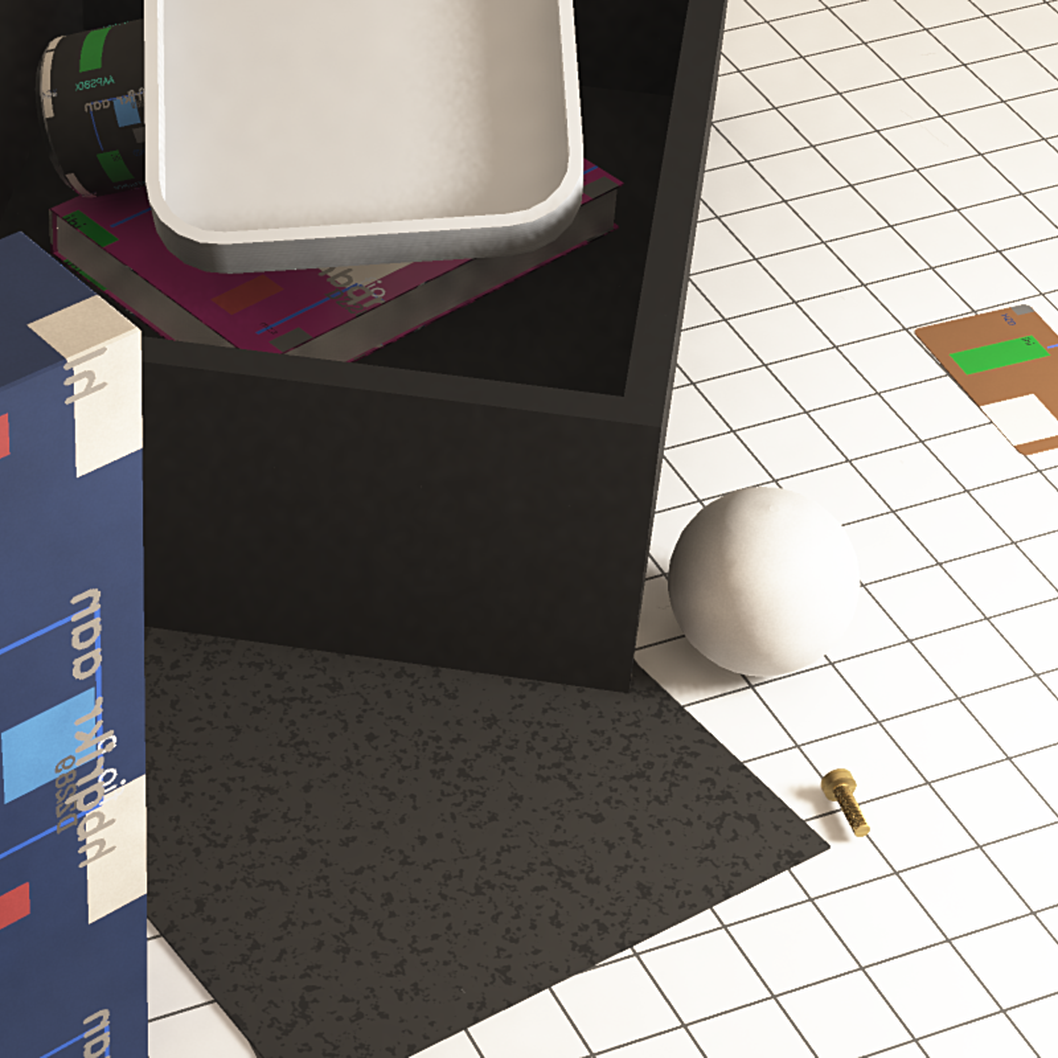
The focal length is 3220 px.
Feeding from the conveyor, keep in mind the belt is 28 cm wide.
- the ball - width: 6.5 cm.
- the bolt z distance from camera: 109.2 cm.
